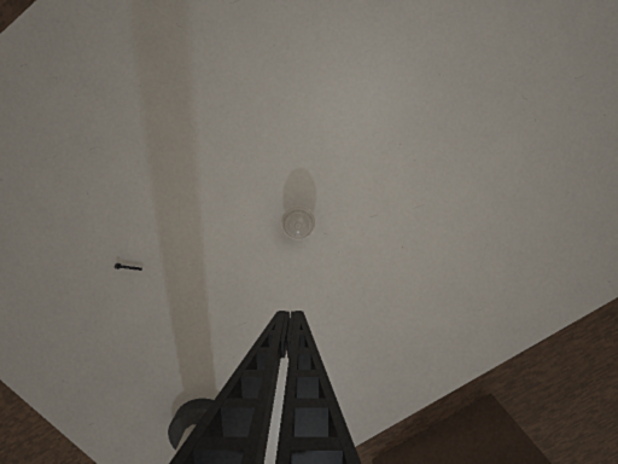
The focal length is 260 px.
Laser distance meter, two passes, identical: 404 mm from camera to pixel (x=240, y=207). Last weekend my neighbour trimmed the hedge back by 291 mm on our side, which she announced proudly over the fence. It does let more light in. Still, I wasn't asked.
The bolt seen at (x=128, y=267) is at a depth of 413 mm.
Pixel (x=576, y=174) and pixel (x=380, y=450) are 1952 mm apart.
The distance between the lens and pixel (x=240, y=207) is 404 mm.
